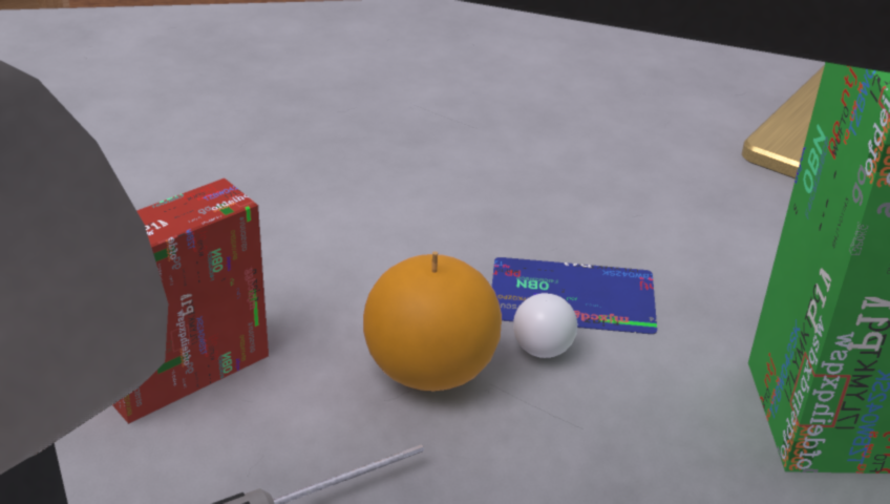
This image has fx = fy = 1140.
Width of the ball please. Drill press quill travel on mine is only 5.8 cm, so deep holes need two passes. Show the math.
Distance from the camera ≈ 54.7 cm
Edges: (513, 326), (576, 326)
Size in pixels = 576 - 513 = 63 px
Real size = distance from the camera · size in pixels / focal length = 54.7 · 63 / 1140 = 3.0 cm
